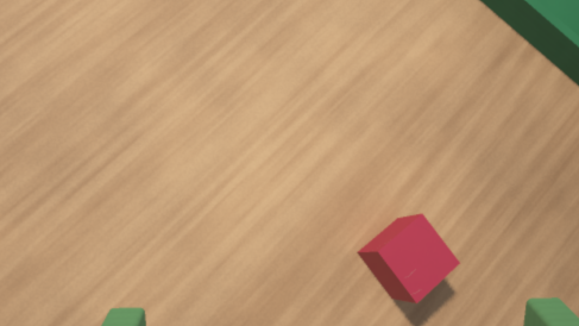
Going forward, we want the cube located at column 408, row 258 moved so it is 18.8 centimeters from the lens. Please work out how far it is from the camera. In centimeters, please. 17.1
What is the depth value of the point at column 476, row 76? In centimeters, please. 21.3
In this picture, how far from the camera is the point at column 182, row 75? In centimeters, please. 18.7
